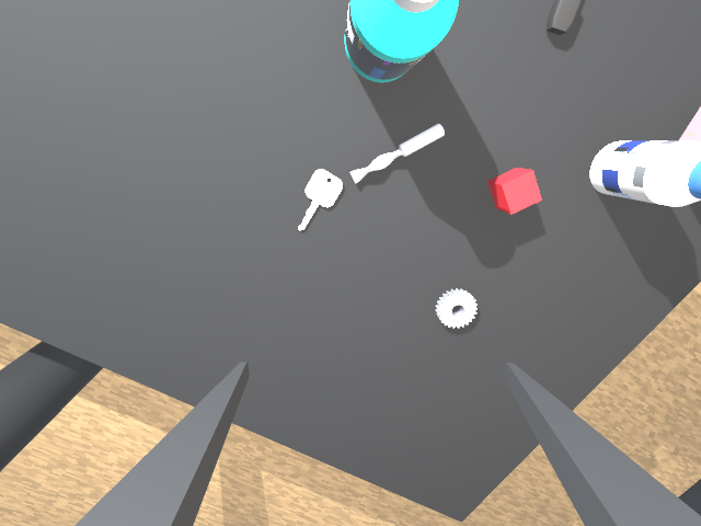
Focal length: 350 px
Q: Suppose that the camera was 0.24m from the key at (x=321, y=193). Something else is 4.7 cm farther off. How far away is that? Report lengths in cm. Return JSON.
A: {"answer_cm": 28.7}
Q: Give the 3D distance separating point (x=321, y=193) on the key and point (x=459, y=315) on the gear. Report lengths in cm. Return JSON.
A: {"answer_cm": 14}
